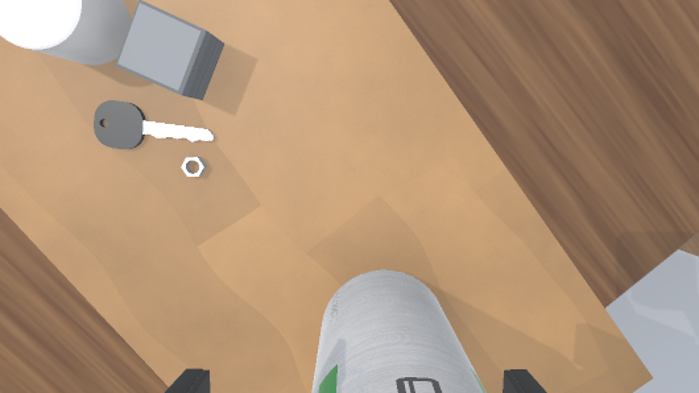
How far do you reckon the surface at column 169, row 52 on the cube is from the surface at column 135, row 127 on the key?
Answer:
50 mm
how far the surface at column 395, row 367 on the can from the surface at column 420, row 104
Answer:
133 mm
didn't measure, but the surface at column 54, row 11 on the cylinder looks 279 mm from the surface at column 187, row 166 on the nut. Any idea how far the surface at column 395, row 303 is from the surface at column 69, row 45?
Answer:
170 mm
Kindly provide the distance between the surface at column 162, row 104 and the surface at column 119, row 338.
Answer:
128 mm
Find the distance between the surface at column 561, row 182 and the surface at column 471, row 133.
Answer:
56 mm
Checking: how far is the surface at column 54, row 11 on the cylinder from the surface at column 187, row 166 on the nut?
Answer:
81 mm
